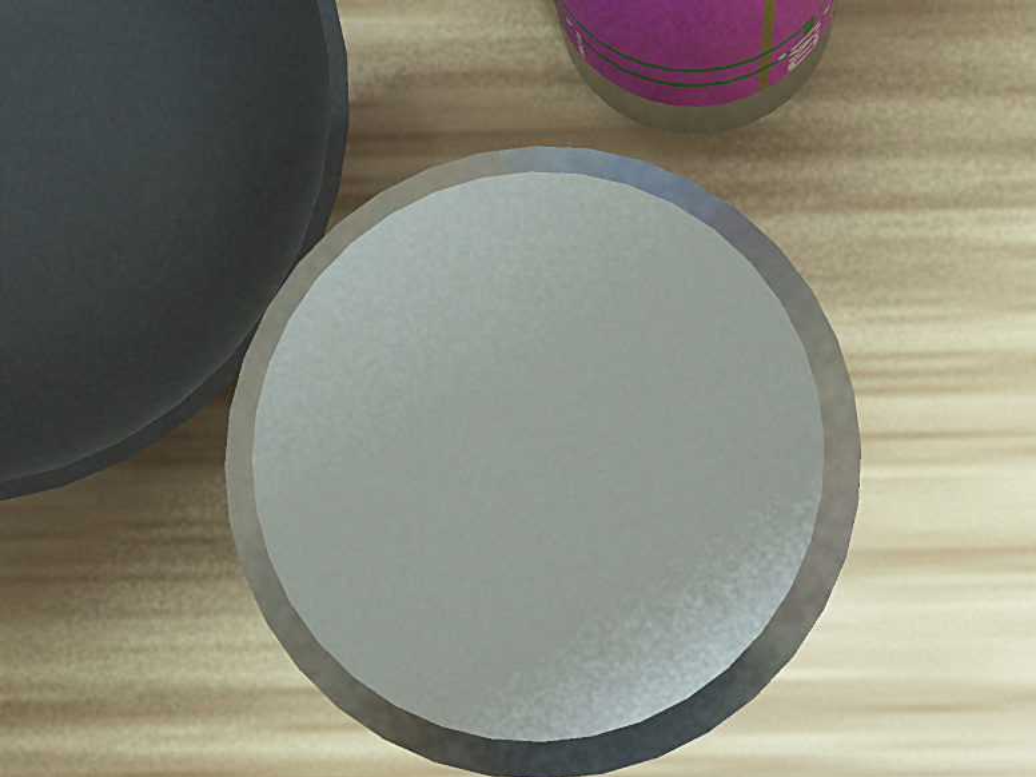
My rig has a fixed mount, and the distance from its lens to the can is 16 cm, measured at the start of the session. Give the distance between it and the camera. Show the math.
Distance ≈ 16.0 cm (given)
There's nothing to calculate: the depth is 16.0 cm.
